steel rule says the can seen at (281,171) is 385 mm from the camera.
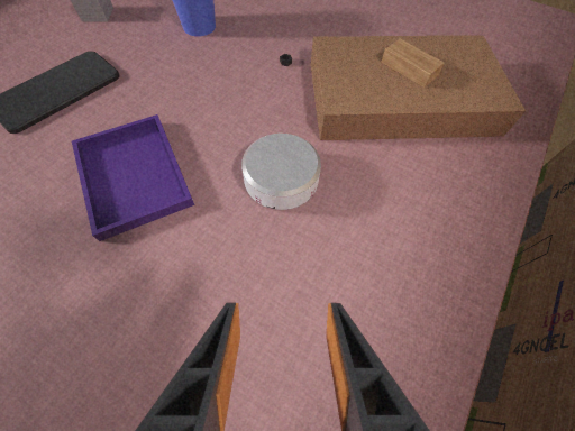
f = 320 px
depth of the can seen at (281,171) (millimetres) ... 385
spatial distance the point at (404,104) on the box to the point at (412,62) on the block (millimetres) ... 64
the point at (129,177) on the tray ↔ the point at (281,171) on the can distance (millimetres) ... 203
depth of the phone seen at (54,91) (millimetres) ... 486
